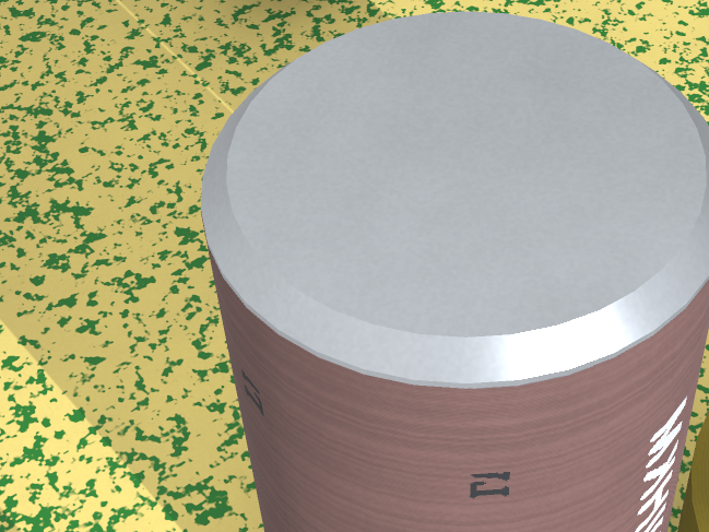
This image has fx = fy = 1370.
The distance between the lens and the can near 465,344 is 17 cm.
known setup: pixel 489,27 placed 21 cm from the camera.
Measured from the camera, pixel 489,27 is 21 cm away.
